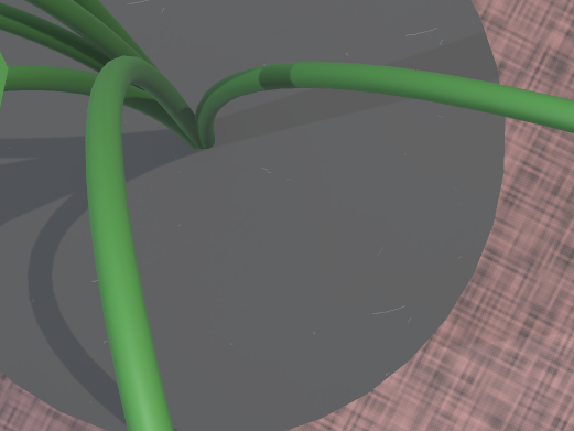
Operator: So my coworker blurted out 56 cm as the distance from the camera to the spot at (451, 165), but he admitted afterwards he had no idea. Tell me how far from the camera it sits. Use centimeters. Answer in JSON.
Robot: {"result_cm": 48}
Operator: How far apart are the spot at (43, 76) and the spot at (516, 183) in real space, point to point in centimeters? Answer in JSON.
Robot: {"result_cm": 27}
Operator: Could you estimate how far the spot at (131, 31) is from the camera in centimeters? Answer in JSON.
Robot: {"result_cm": 48}
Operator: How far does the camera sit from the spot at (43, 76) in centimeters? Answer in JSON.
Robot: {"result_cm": 35}
